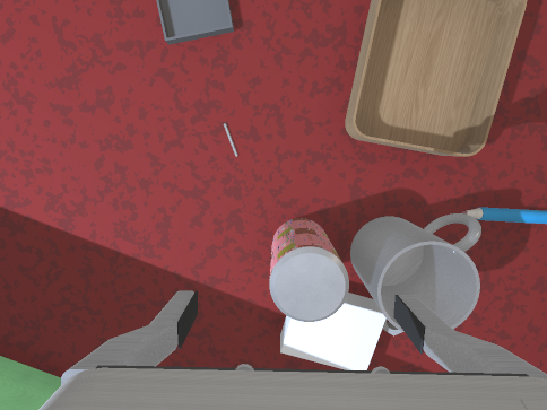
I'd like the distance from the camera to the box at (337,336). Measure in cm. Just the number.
36.2
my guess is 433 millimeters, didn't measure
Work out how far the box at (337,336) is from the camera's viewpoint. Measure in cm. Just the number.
36.2
